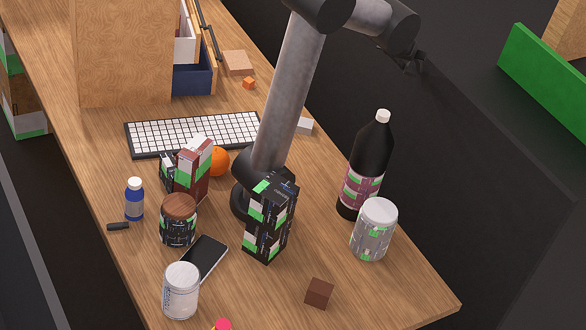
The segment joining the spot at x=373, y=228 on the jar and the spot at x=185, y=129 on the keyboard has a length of 0.58 m.
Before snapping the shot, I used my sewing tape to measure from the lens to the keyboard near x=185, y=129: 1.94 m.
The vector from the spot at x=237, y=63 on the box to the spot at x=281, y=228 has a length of 0.7 m.
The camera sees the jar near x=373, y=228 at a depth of 1.66 m.
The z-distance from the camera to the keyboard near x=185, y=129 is 1.94 m.
